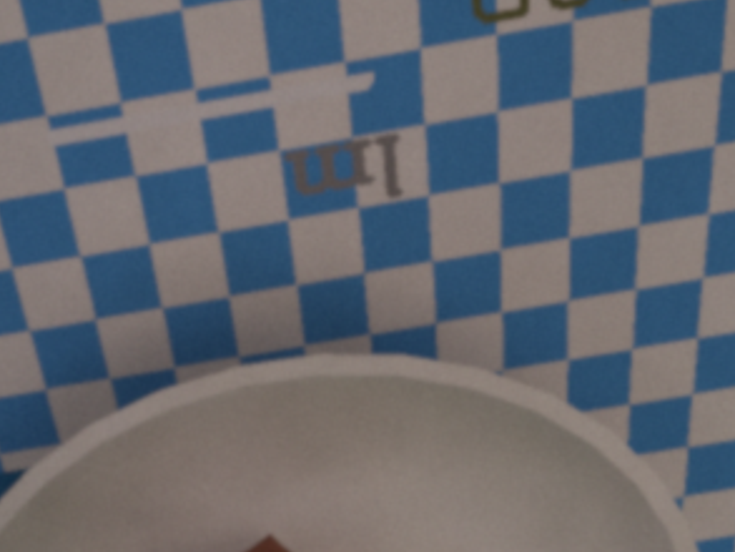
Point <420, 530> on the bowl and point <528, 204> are 6 cm apart.
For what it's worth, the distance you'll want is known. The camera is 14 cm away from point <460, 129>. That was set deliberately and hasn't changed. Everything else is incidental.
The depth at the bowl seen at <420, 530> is 16 cm.
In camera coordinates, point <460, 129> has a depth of 14 cm.
